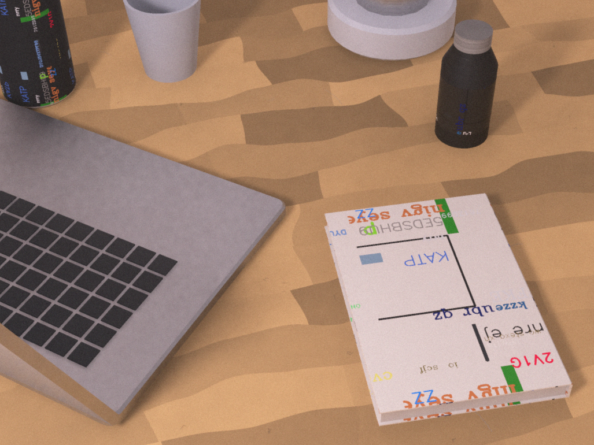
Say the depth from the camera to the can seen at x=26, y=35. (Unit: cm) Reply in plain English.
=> I'd estimate 85.5cm.
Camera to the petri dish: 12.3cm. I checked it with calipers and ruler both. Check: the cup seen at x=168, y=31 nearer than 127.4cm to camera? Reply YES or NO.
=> YES.
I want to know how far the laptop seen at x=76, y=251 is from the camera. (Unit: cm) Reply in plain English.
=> Maybe 76.3cm.
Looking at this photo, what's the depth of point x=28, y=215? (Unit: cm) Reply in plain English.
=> 79.3cm.
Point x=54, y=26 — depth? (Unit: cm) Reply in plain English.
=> Maybe 86.8cm.
